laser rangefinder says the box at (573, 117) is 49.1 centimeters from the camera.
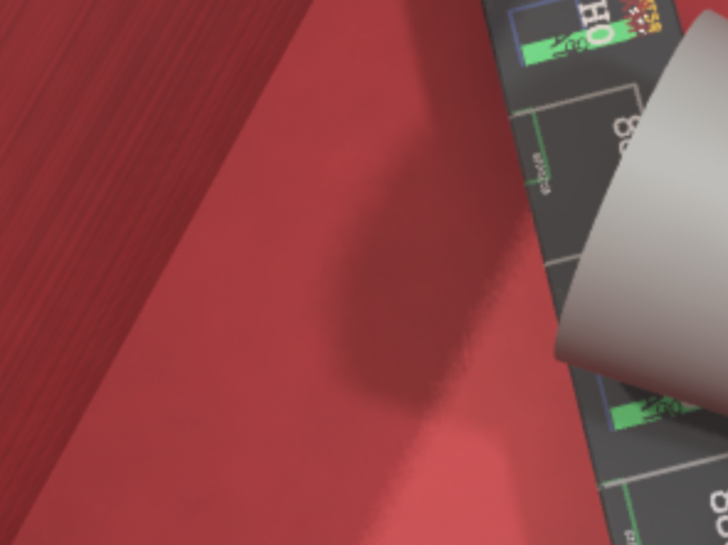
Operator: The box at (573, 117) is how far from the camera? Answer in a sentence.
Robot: The box at (573, 117) has a depth from the camera of 49.1 centimeters.
